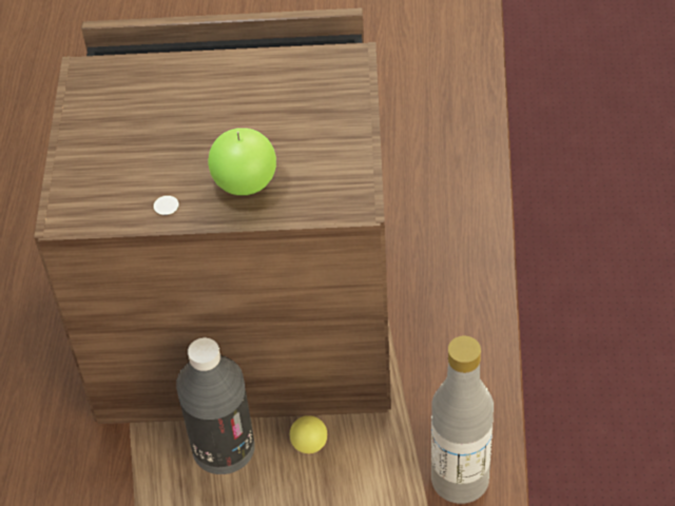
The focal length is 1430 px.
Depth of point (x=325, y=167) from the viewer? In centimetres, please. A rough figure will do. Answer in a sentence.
Point (x=325, y=167) is at a depth of 136 centimeters.

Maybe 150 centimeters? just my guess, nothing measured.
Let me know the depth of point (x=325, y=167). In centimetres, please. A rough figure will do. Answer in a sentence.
The camera depth at point (x=325, y=167) is 136 centimeters.

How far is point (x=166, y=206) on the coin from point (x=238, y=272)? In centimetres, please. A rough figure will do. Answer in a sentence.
The Euclidean distance from point (x=166, y=206) on the coin to point (x=238, y=272) measures 9 centimeters.

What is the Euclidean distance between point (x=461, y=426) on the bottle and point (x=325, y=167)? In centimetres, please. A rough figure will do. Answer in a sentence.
The distance from point (x=461, y=426) on the bottle to point (x=325, y=167) is 28 centimeters.

